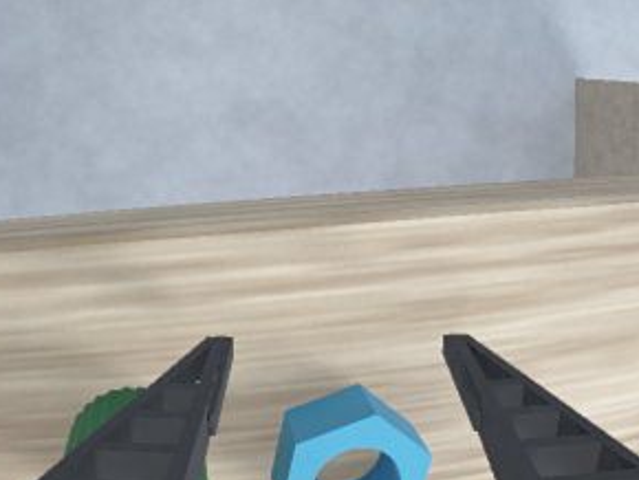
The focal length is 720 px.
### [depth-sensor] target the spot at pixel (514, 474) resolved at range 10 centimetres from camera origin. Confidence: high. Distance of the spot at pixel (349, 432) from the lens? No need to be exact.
16 centimetres.

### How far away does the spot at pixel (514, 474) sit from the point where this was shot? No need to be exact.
10 centimetres.

